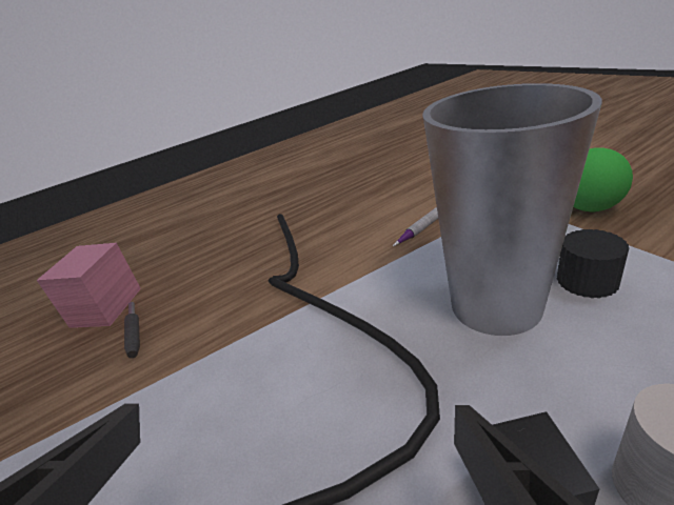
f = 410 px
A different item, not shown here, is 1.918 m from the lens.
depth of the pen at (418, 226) 0.298 m
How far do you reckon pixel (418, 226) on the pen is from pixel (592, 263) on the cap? 0.116 m
